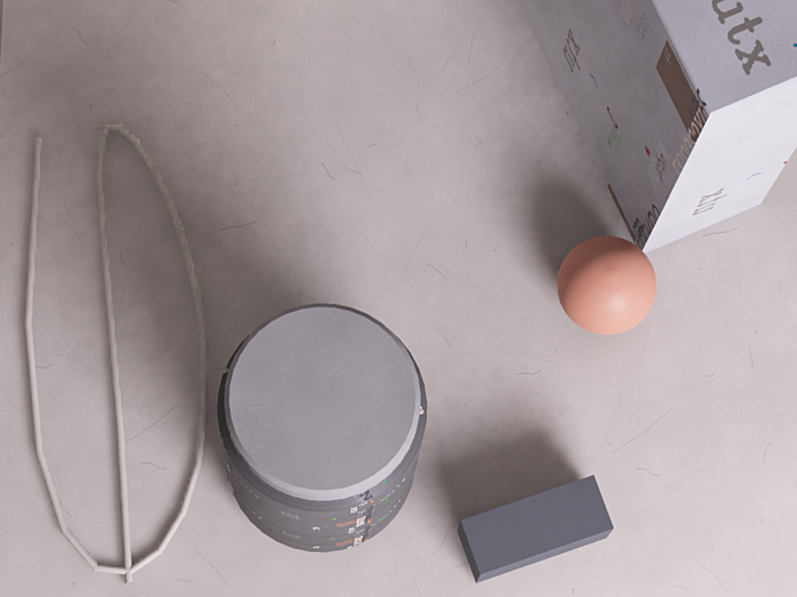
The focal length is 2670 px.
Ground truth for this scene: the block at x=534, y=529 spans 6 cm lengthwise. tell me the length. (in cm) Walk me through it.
Physical size = 6.0 cm (given)
No estimate is needed, so the answer is 6.0 cm.
